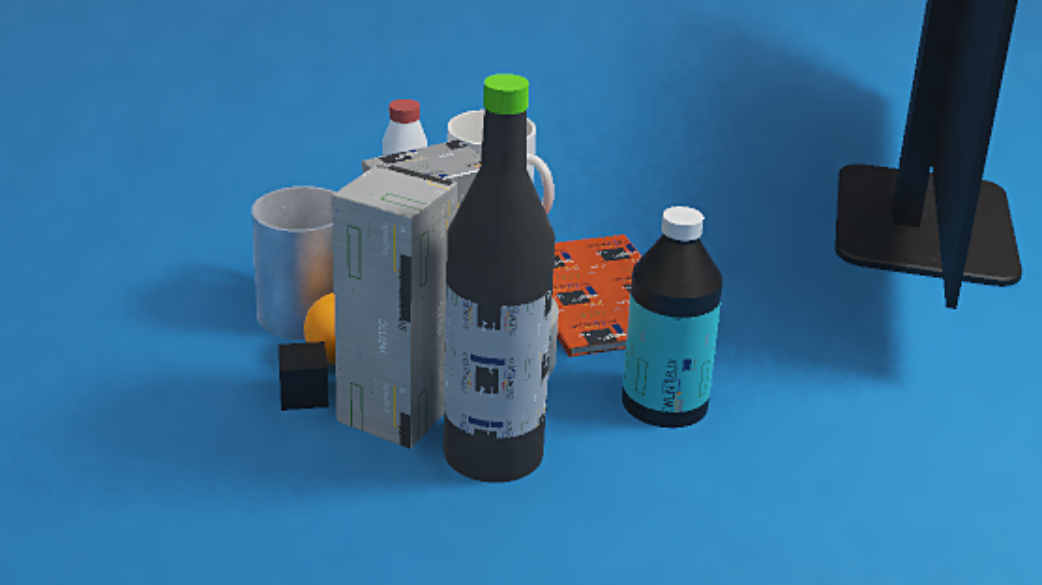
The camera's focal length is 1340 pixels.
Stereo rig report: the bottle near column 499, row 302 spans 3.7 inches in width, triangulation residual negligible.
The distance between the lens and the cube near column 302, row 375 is 53.2 inches.
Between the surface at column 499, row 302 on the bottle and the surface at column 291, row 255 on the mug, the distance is 13.2 inches.
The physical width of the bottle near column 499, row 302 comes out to 3.7 inches.
